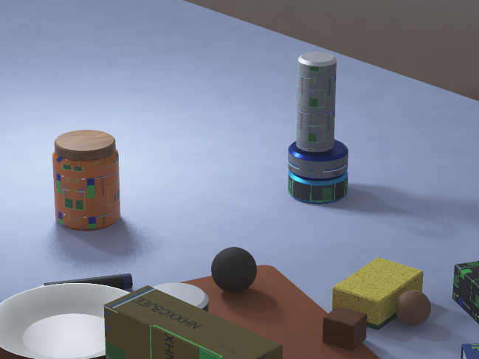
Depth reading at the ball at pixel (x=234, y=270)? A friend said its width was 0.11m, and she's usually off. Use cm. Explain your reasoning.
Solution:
Real size ≈ 5.5 cm
Edge pixels: (218, 285), (249, 253)
Apparent size = √((249 - 218)² + (285 - 253)²) = 45 px
Focal length ≈ 1590 px
Distance from the camera = focal length × real size / apparent size = 1590 × 5.5 / 45 = 194.3 cm
